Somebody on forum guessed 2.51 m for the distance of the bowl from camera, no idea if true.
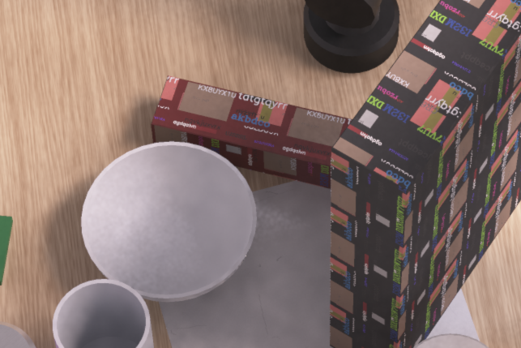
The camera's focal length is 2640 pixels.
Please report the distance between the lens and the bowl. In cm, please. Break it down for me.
Physical size ≈ 12.7 cm
Opposite edges: (95, 179), (243, 260)
Size in the image = √((243 - 95)² + (260 - 179)²) = 169 px
Distance = focal length × physical size / size in the image = 2640 × 12.7 / 169 = 198.4 cm
